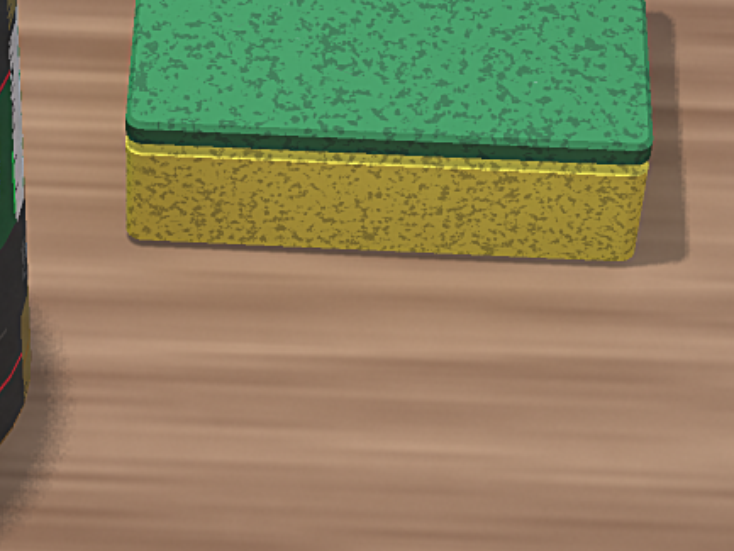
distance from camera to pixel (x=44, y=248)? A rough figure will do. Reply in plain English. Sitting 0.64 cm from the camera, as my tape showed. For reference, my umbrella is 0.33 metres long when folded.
Roughly 0.64 metres. The 0.64 cm figure must have the wrong number or unit.
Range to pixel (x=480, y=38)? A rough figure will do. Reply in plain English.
Looks like 0.63 metres.
